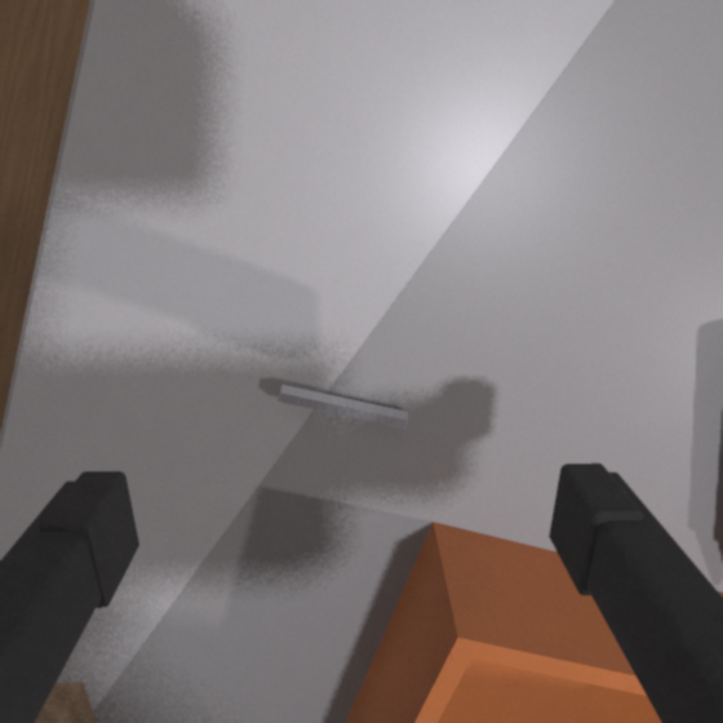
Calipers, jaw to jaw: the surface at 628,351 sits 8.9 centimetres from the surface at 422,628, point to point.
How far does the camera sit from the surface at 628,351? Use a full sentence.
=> The camera is separated from the surface at 628,351 by 13.3 centimetres.
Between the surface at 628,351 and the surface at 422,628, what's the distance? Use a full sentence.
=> Going straight from the surface at 628,351 to the surface at 422,628 covers 8.9 centimetres.
